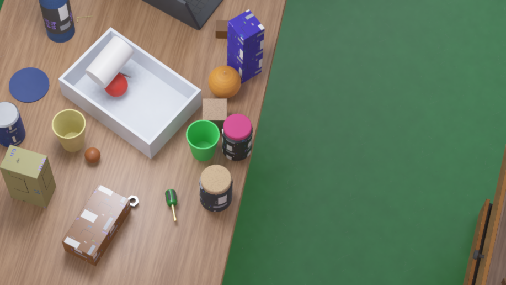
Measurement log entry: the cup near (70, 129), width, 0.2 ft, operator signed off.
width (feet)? 0.2
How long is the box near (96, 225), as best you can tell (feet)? 0.4
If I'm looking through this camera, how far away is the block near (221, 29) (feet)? 7.1
